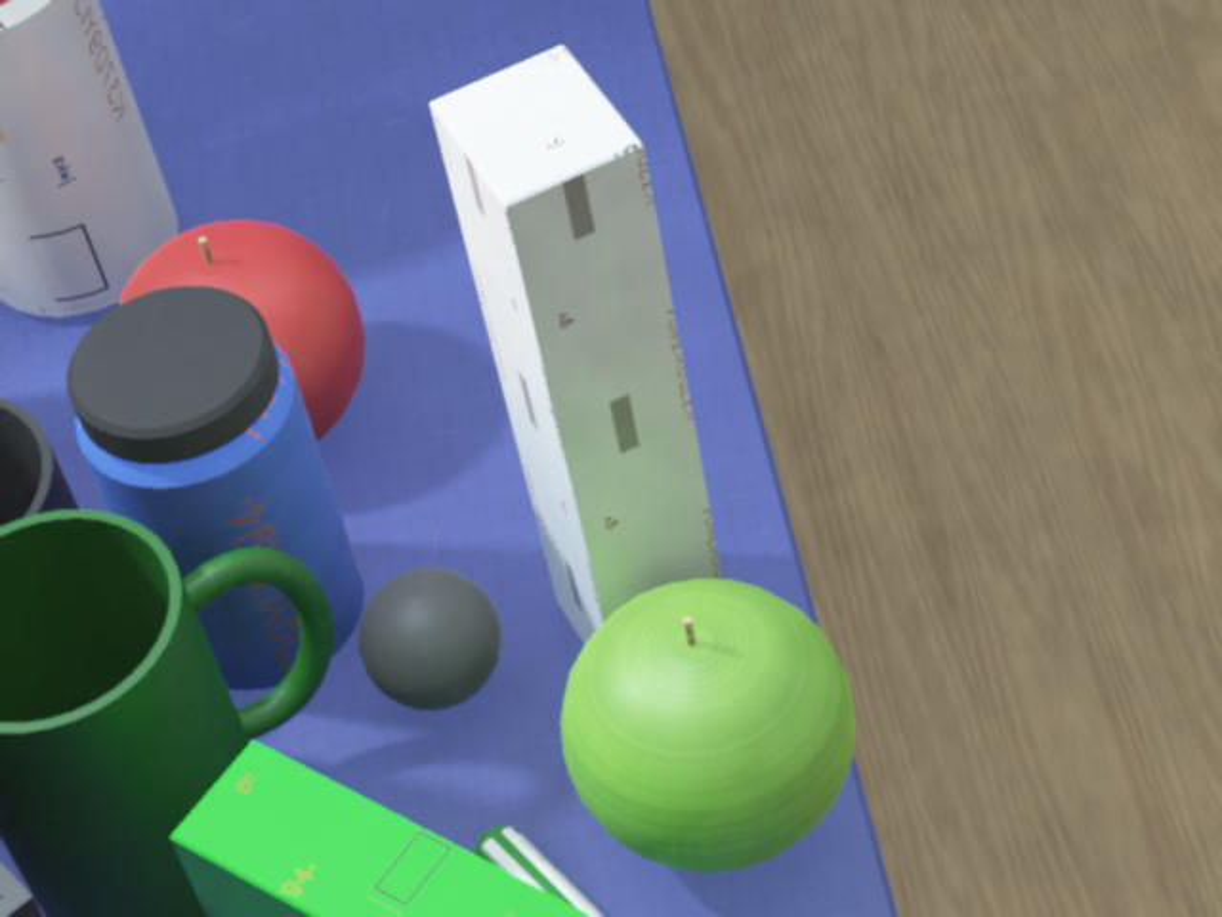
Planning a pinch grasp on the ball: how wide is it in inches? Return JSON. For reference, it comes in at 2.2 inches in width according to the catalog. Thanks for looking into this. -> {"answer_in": 2.2}
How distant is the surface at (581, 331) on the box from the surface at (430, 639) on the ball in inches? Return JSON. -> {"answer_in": 7}
